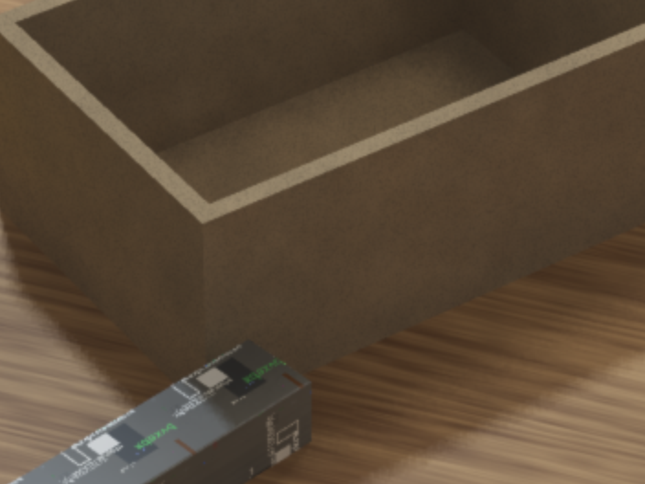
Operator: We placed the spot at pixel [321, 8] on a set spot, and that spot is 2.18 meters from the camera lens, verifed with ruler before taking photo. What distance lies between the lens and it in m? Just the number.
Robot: 2.18
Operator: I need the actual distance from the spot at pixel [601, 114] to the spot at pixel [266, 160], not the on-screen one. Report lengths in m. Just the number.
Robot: 0.2
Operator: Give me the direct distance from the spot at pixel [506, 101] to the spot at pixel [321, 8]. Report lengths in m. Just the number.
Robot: 0.2
